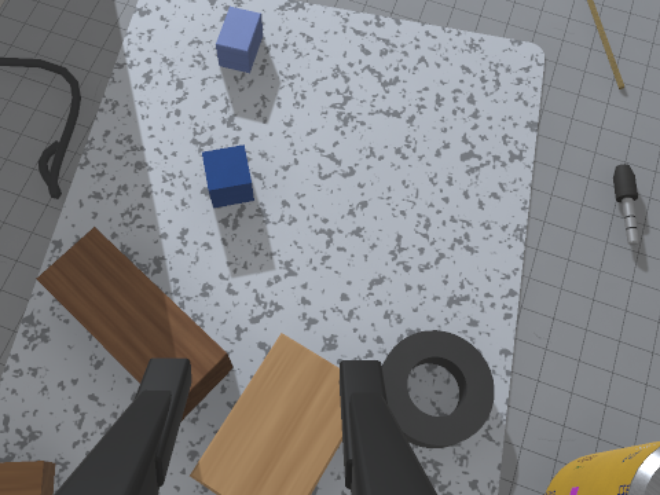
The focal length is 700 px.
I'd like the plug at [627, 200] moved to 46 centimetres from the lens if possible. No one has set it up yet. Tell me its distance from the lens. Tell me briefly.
44 centimetres from the camera.
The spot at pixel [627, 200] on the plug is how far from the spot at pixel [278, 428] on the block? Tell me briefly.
I get 25 centimetres.
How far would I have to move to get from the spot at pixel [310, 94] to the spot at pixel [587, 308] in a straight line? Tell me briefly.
It comes to 22 centimetres.
